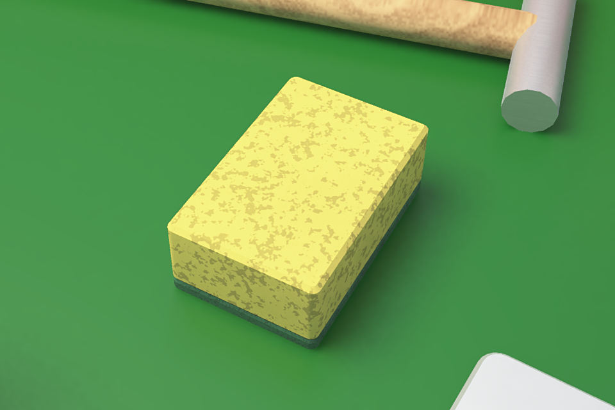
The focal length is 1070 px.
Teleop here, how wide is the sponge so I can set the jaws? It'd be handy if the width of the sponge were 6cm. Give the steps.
Depth ≈ 45.3 cm
Edges: (224, 157), (376, 255)
Size in the image = √((376 − 224)² + (255 − 157)²) = 181 px
Real size = depth × size in the image ÷ focal length = 45.3 × 181 ÷ 1070 = 7.7 cm
